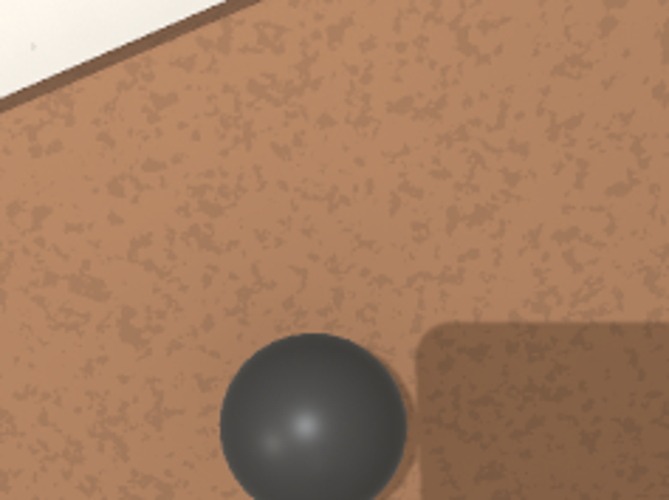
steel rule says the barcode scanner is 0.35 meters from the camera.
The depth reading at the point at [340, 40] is 0.264 meters.
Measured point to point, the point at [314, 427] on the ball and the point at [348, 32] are 0.085 meters apart.
